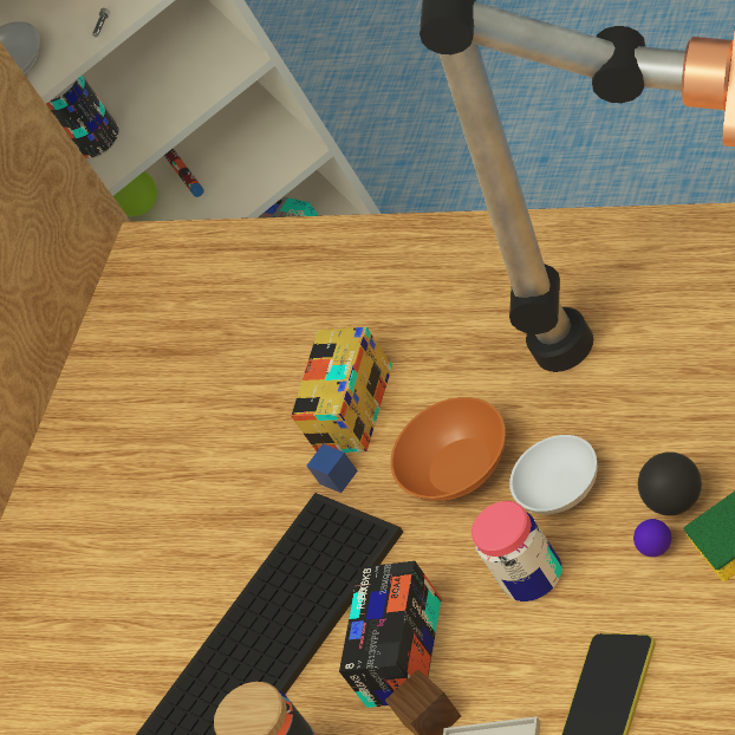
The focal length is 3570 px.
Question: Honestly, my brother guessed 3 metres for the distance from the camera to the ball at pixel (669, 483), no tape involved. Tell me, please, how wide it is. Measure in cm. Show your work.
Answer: Distance from the camera ≈ 370.5 cm
Edge pixels: (647, 506), (692, 461)
Apparent span = √((692 - 647)² + (506 - 461)²) = 64 px
True span = distance from the camera × apparent span / focal length = 370.5 × 64 / 3570 = 6.6 cm
